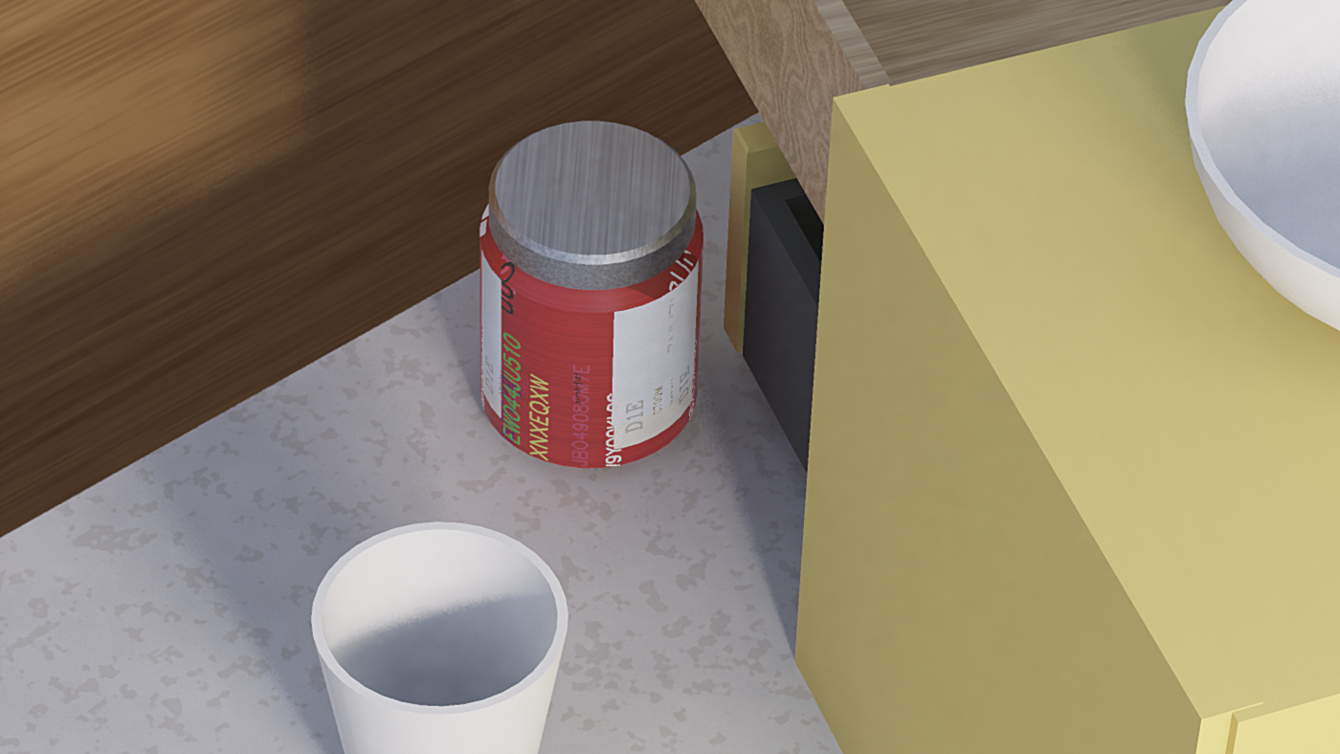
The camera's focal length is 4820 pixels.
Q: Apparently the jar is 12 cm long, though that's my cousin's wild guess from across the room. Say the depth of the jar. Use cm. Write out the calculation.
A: Actual size ≈ 11.0 cm
Opposite edges: (591, 121), (591, 467)
Apparent size = 467 − 121 = 346 px
Depth = focal length × actual size / apparent size = 4820 × 11.0 / 346 = 153.2 cm
